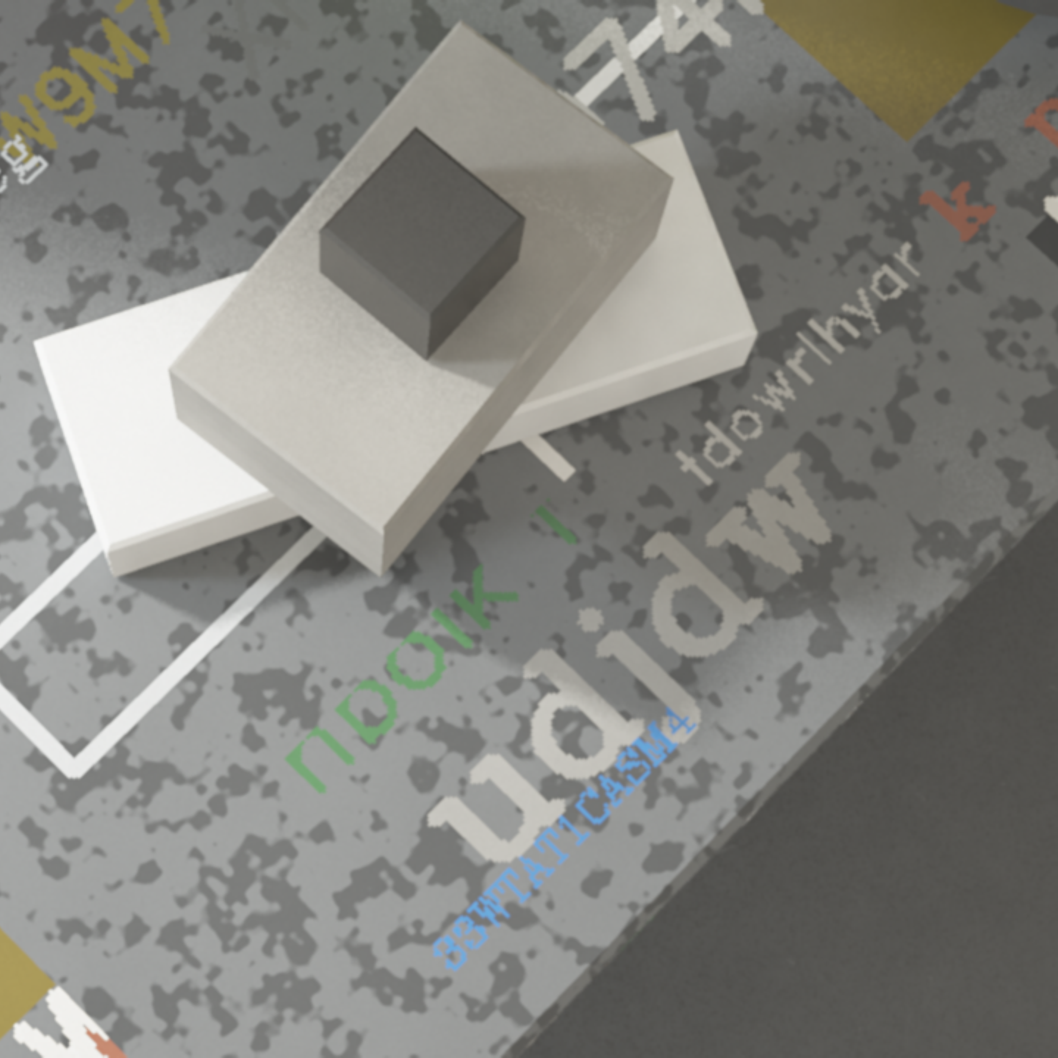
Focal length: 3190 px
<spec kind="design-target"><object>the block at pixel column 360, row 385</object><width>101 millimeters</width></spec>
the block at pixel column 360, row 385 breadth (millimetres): 52
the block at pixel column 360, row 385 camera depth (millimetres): 531
